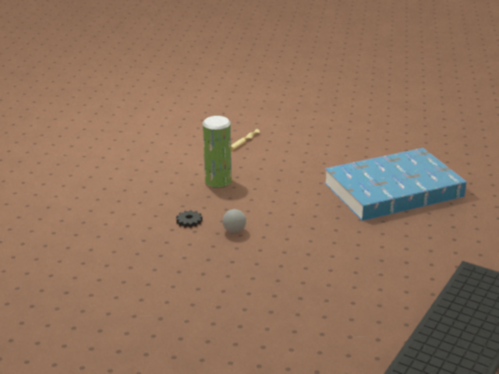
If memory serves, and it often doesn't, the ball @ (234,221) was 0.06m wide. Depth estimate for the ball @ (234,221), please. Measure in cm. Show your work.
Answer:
Physical size ≈ 4.1 cm
Edges: (222, 221), (245, 221)
Size in the image = 245 − 222 = 23 px
Focal length ≈ 850 px
Distance from the camera = focal length × physical size ÷ size in the image = 850 × 4.1 ÷ 23 = 151.5 cm
